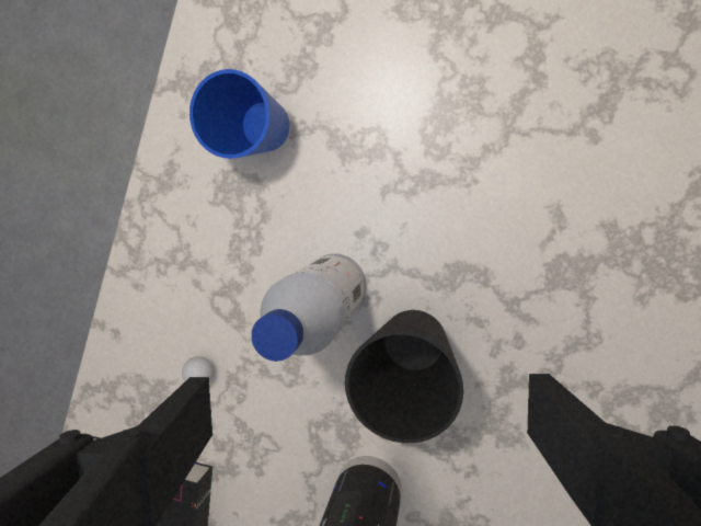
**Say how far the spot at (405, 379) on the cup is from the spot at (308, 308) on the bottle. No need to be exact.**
Roughly 16 centimeters.

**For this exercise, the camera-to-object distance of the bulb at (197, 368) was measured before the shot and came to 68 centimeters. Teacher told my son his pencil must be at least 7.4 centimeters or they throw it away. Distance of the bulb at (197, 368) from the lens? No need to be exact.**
68 centimeters from the camera.

